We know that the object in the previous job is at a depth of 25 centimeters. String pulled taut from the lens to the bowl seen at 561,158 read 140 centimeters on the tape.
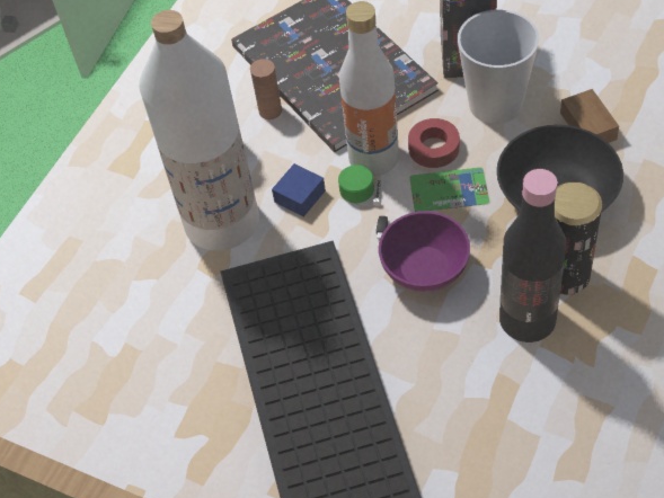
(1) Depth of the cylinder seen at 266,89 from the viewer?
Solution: Along the camera's viewing axis, the cylinder seen at 266,89 is 144.5 centimeters out.
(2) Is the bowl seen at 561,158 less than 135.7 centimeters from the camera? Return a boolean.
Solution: false
